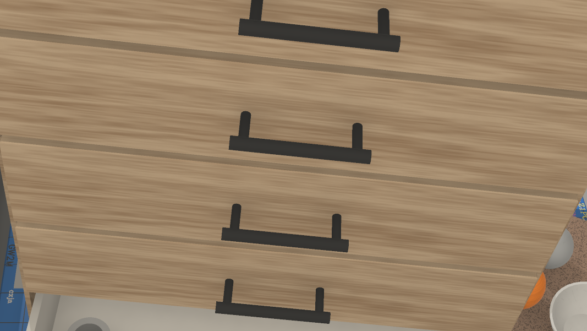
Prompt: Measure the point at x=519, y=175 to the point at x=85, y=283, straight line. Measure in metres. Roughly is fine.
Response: 0.42 m

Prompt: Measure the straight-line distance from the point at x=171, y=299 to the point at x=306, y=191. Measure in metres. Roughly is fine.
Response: 0.22 m

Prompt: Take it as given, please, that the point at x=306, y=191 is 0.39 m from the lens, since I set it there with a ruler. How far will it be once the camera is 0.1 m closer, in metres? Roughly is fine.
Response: 0.29 m

